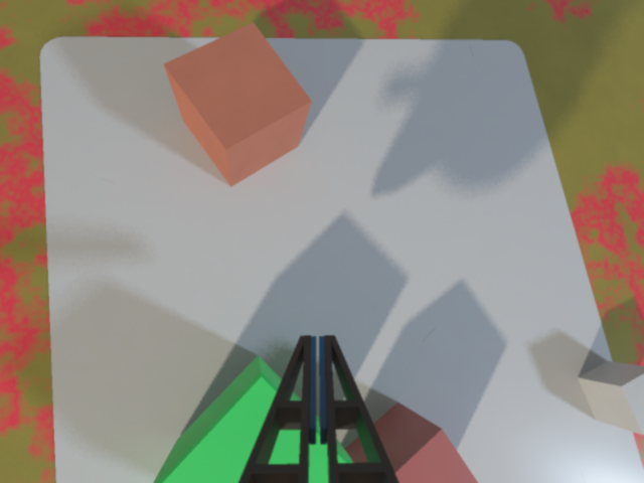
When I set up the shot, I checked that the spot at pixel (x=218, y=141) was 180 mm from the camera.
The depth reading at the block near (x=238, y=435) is 149 mm.
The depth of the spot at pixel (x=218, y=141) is 180 mm.
